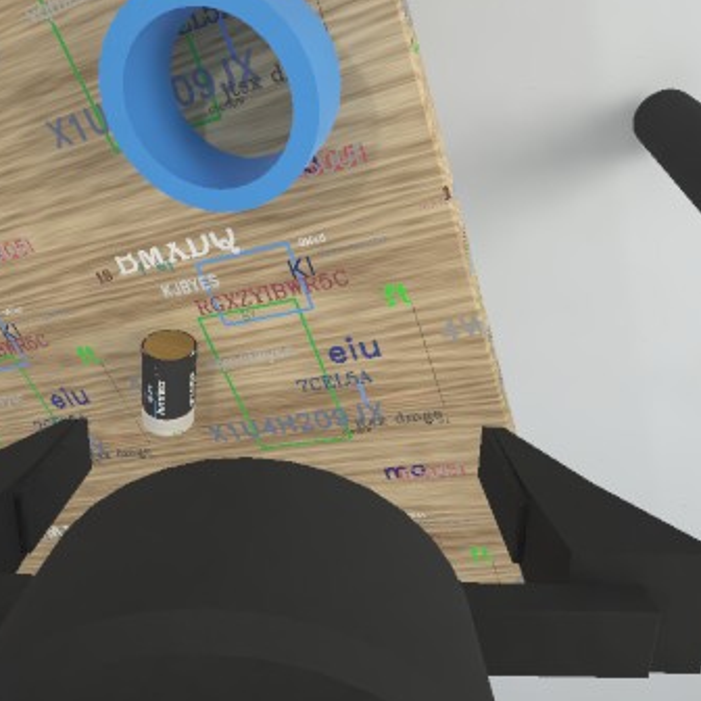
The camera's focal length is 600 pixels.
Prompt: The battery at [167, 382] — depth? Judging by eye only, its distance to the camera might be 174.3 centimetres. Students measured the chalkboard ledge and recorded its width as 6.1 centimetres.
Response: Close to 36.5 centimetres.

